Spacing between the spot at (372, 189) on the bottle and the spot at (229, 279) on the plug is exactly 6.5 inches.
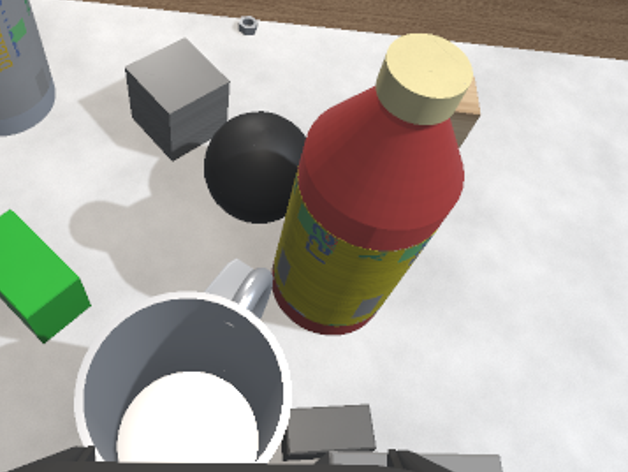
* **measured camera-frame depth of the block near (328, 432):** 13.6 inches
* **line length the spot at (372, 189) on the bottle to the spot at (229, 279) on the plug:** 6.5 inches
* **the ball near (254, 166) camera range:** 14.9 inches
